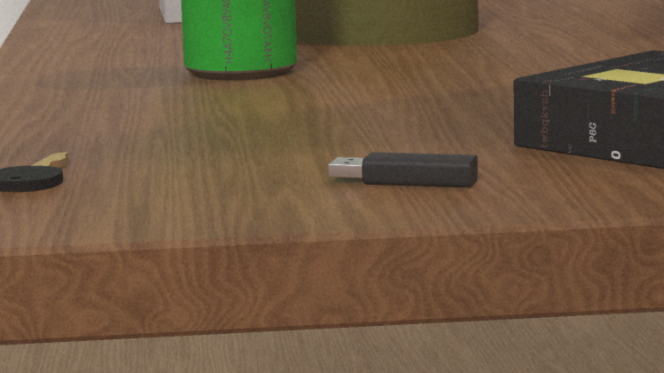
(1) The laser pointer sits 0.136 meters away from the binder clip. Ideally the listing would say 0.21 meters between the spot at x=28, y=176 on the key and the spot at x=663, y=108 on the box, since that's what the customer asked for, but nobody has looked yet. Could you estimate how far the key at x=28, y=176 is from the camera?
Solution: 0.627 meters
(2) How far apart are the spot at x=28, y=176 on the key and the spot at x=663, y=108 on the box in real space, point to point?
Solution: 0.217 meters
